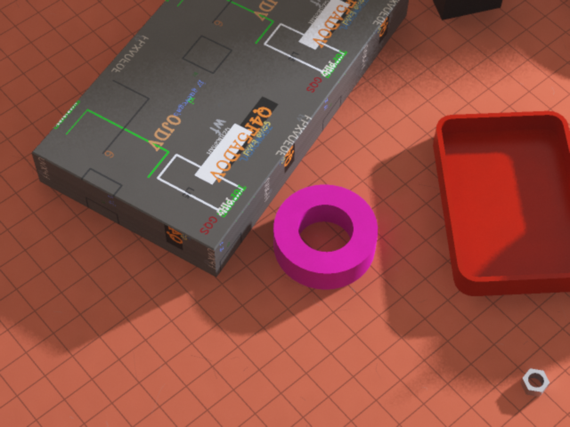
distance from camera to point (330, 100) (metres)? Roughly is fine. 0.73
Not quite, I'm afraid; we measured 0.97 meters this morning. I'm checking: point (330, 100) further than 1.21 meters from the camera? no
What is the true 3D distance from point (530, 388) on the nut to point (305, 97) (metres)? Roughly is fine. 0.29
